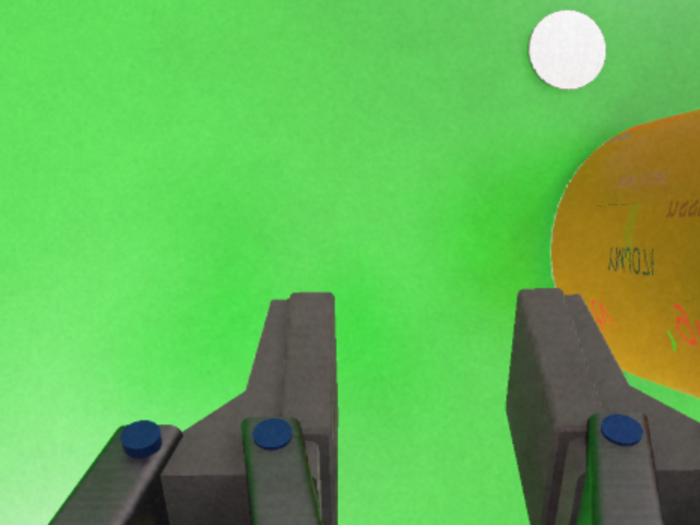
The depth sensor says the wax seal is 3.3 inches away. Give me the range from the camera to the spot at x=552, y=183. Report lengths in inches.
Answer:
8.9 inches.
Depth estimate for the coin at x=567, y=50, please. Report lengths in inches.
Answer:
8.8 inches.
